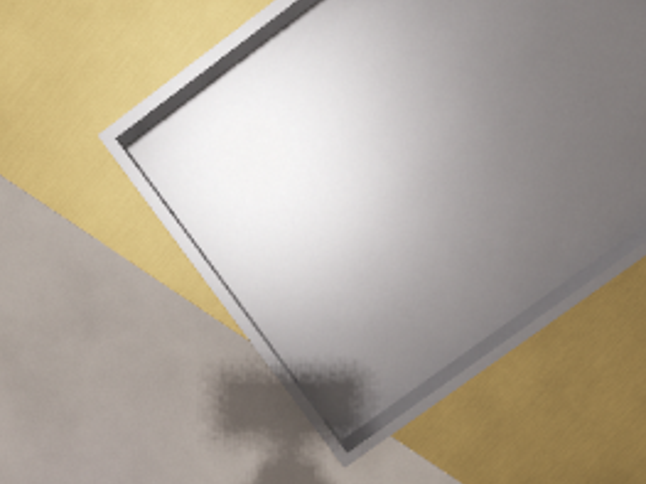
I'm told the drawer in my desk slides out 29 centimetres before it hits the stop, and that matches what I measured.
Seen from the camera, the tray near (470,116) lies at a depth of 36 centimetres.
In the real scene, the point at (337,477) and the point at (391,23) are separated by 21 centimetres, point to point.
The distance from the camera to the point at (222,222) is 35 centimetres.
